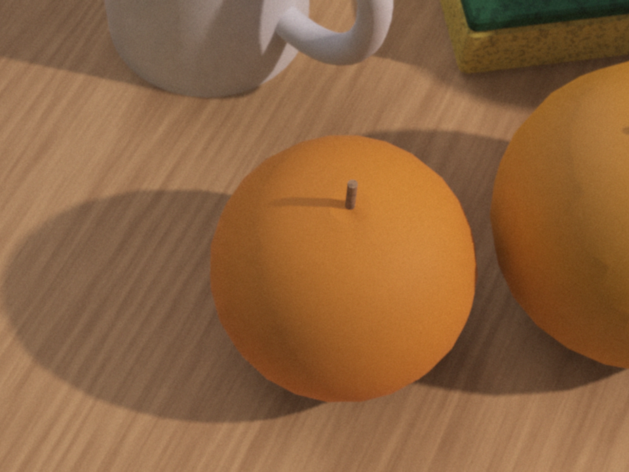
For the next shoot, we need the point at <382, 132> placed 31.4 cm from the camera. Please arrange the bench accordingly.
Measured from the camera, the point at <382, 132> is 40.5 cm away.
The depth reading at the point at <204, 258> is 38.1 cm.
